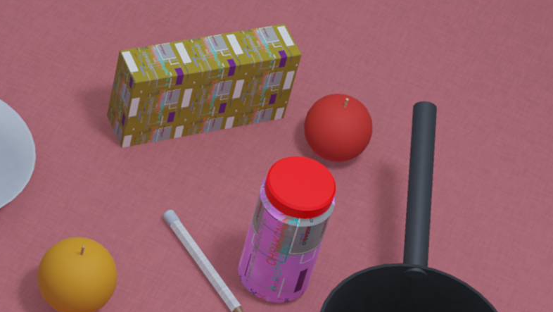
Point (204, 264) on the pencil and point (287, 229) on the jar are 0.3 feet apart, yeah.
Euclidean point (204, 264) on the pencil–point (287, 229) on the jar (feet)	0.3
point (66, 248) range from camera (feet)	4.8
